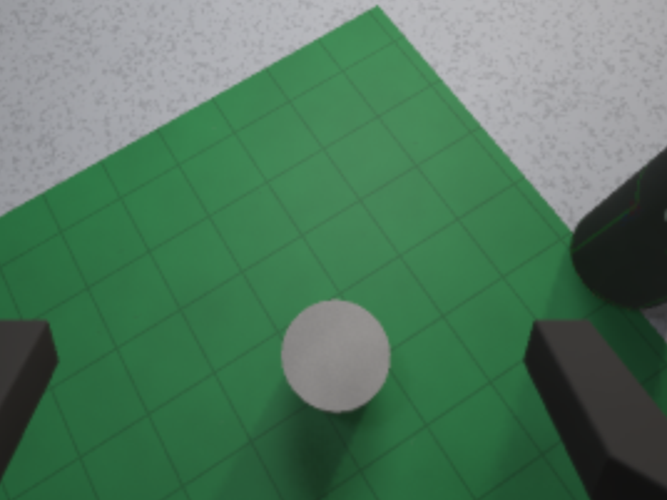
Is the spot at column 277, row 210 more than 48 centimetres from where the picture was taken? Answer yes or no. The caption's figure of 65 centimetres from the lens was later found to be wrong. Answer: no
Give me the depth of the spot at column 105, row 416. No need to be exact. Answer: 27 centimetres
